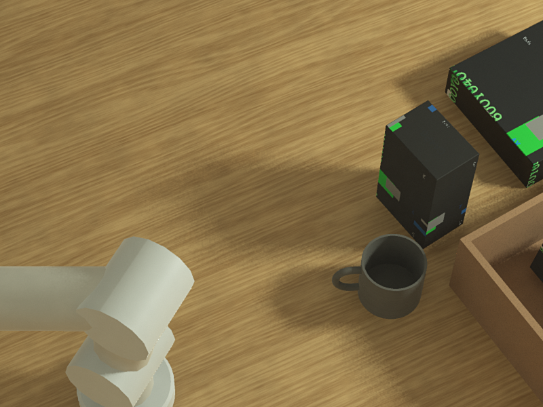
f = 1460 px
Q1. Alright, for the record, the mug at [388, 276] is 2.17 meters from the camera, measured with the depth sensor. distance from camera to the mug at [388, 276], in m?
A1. 2.17 meters

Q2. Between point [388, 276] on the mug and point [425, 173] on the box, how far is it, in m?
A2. roughly 0.19 meters

